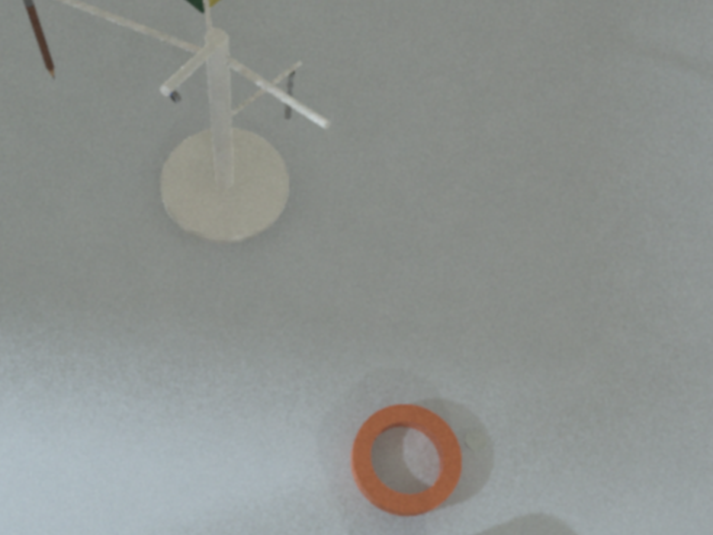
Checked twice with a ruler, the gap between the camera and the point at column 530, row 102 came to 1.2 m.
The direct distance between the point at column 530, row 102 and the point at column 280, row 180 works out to 0.344 m.
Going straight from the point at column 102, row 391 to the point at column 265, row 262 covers 0.24 m.
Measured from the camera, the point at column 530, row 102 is 1.2 m away.
